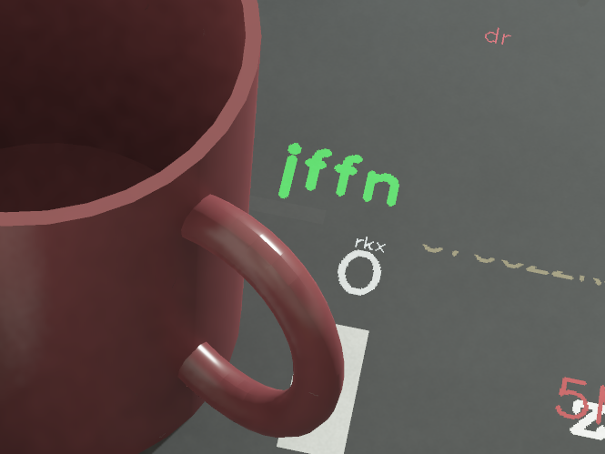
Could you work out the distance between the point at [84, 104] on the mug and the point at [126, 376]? 85 millimetres
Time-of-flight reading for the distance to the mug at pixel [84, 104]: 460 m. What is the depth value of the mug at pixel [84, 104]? That 460 m doesn't fit this picture. I'd estimate 458 millimetres.
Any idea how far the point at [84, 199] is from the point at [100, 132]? 17 millimetres
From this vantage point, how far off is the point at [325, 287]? 458 millimetres
